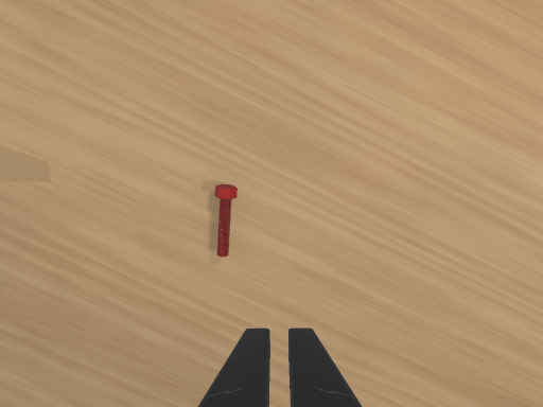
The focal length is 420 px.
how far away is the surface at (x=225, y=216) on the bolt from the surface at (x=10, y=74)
0.122 m
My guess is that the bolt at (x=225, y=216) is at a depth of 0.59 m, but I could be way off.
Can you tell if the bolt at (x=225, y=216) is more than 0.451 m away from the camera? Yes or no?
no
